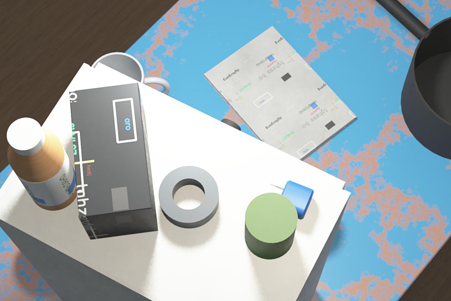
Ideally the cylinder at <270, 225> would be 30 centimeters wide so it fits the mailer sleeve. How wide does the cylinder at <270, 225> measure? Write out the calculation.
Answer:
Depth: about 81.1 cm
Endpoints: (244, 224), (296, 227)
Apparent size = sqrt((296 - 244)^2 + (227 - 224)^2) = 52 px
Focal length: about 890 px
Real size = depth * apparent size / focal length = 81.1 * 52 / 890 = 4.7 cm
